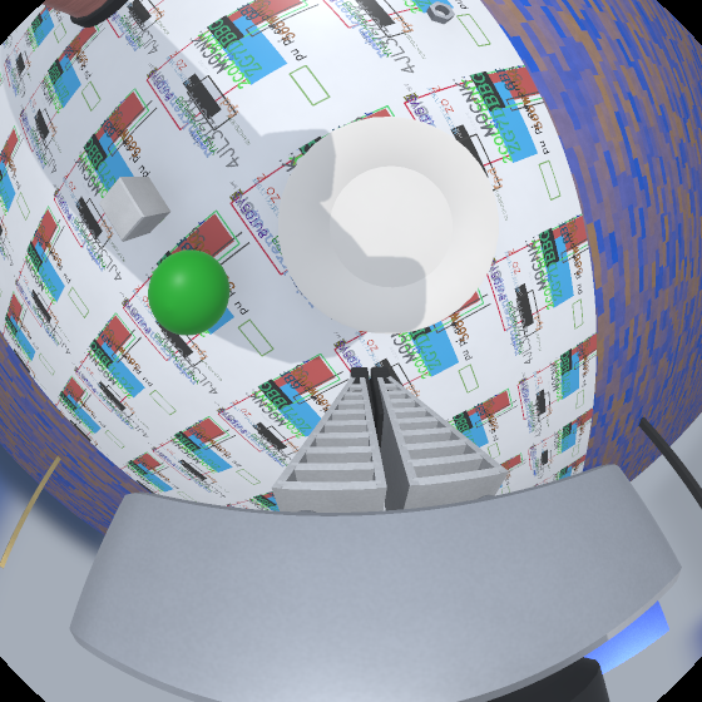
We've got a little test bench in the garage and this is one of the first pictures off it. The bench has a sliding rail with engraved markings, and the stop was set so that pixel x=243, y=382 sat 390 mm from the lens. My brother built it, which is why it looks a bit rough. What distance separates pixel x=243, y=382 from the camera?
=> 390 mm
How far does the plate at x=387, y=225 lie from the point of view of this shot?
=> approximately 291 mm
